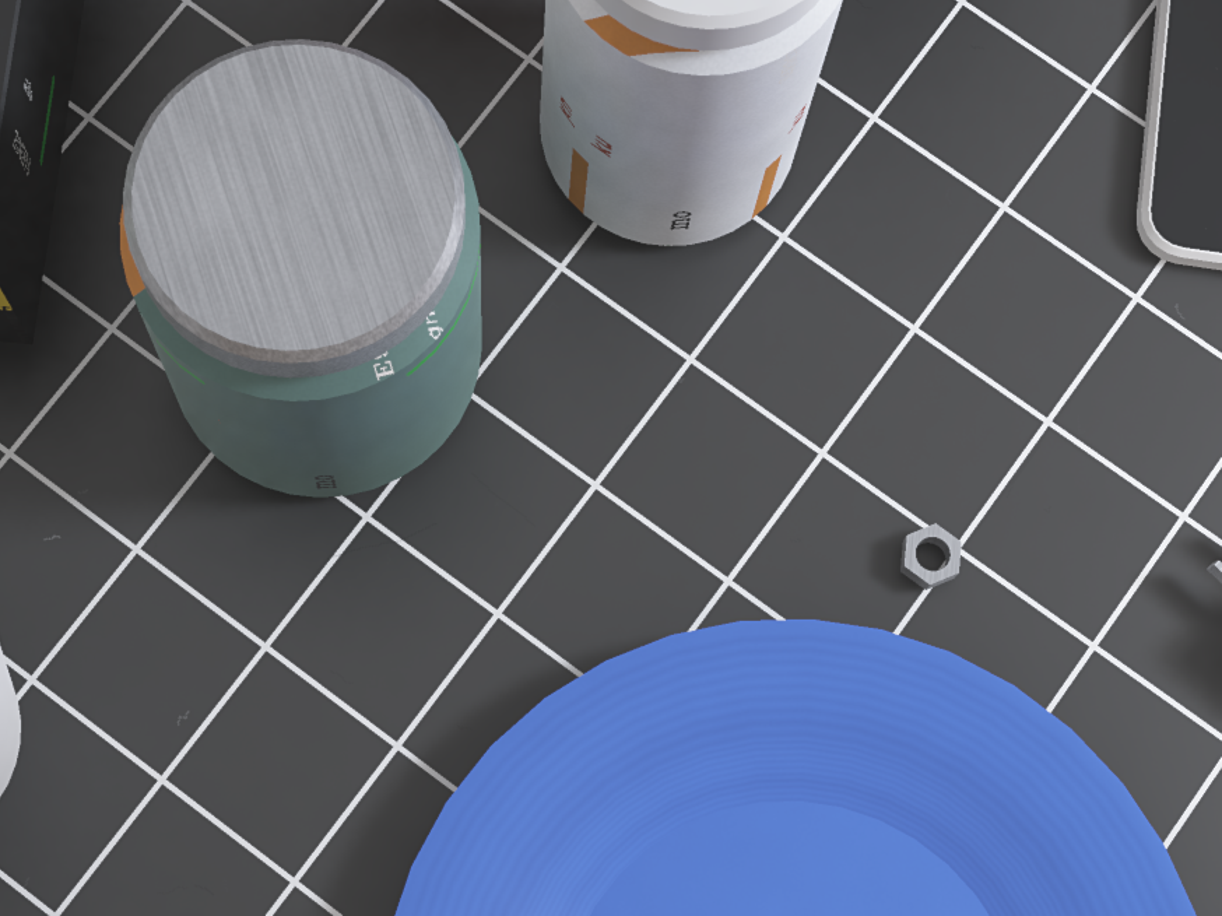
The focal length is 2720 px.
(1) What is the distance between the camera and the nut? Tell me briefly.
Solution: The nut sits about 63.9 cm away.
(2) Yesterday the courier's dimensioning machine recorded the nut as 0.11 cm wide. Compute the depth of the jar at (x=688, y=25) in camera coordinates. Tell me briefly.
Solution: It's about 53.4 cm away.
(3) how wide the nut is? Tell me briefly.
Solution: About 1.5 cm, going by the photo. Is 0.11 cm a typo?
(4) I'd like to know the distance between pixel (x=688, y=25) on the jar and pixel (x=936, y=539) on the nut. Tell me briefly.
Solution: Somewhere around 16.3 cm.
